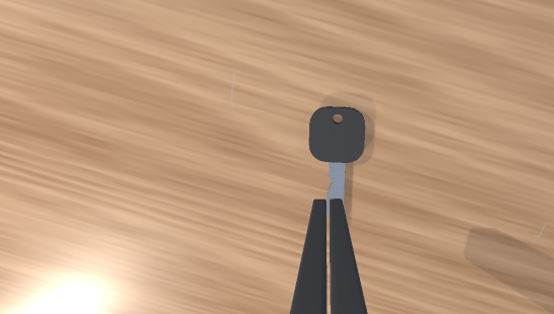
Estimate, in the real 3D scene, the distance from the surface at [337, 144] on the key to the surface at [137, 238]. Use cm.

10

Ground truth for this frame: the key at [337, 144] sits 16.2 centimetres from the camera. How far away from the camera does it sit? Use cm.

16.2

